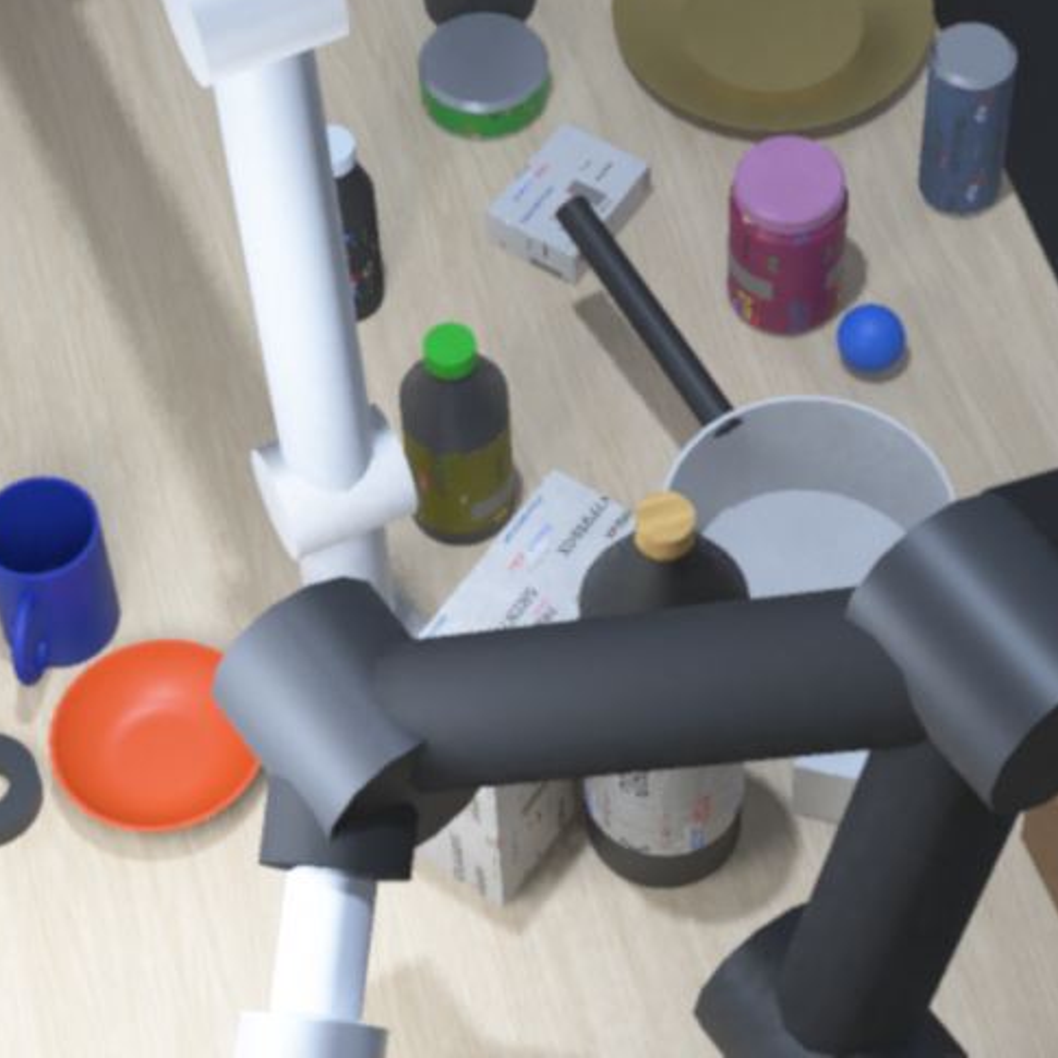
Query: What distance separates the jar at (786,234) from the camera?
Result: 210 centimetres
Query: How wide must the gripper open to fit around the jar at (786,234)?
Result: 7 centimetres
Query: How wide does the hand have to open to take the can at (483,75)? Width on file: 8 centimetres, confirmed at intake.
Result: 8 centimetres
